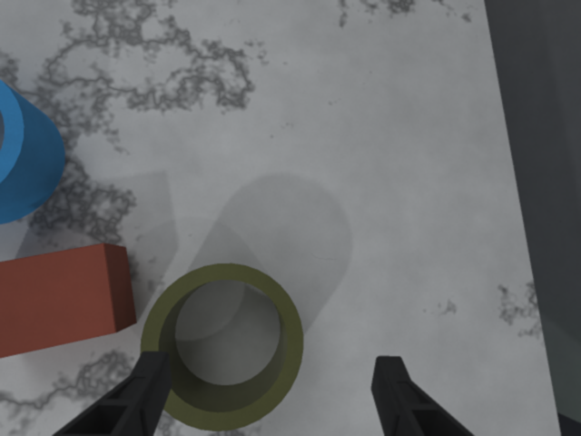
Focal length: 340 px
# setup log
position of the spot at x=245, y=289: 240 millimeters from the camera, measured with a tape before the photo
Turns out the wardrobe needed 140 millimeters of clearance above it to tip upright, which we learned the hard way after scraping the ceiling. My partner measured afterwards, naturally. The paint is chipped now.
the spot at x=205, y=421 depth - 183 millimeters
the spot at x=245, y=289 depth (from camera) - 240 millimeters
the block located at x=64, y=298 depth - 191 millimeters
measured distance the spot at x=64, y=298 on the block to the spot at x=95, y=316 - 20 millimeters
